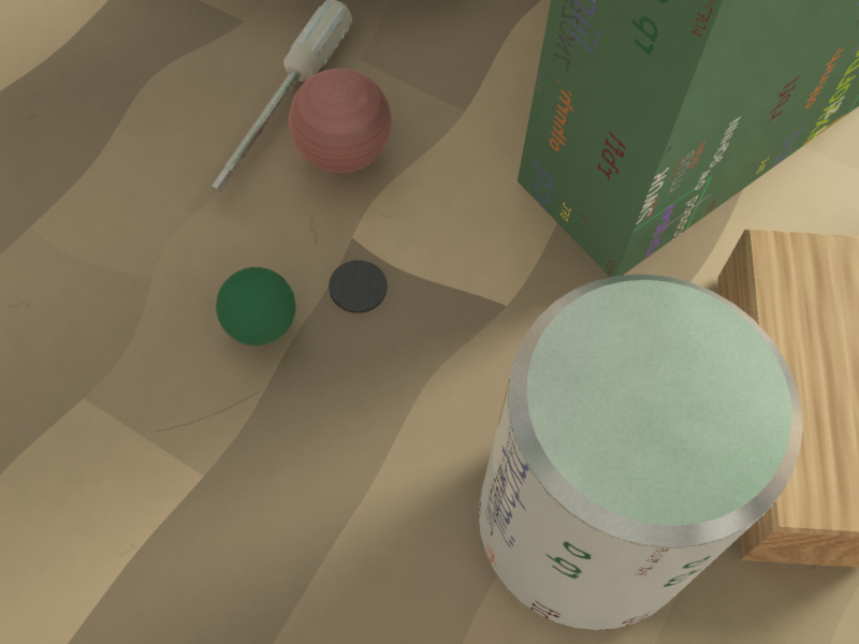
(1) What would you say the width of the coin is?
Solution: 2.1 cm or so.
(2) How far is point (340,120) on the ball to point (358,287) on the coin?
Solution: About 6.2 cm apart.
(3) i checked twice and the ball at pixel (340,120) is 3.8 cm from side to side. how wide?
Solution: 3.8 cm wide.
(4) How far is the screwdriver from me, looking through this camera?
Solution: 42.5 cm from the camera.
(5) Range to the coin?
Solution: Depth: 39.1 cm.
